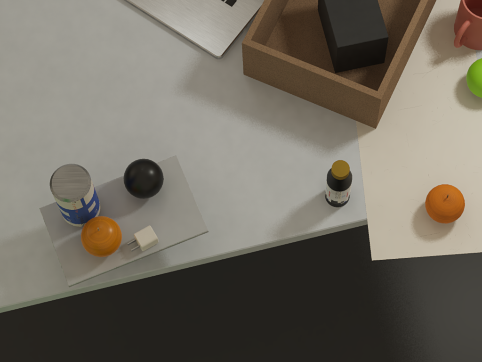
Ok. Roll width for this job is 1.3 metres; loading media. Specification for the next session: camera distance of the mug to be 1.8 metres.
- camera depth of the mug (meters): 2.19
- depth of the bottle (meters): 2.08
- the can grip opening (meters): 0.06
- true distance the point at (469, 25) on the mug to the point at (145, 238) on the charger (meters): 0.68
